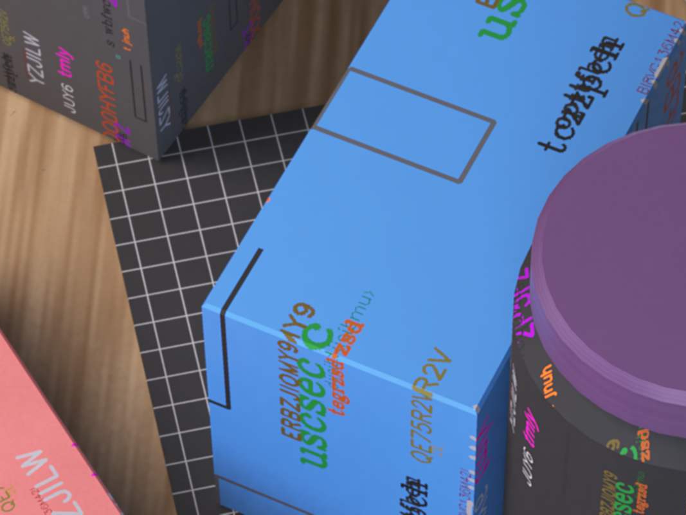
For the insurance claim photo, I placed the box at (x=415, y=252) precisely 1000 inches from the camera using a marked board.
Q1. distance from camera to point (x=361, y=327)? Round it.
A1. ~29 inches

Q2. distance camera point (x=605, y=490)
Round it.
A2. ~27 inches

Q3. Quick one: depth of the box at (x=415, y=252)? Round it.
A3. I think there's been a mix-up: it looks like 29 inches, not 1000 inches.

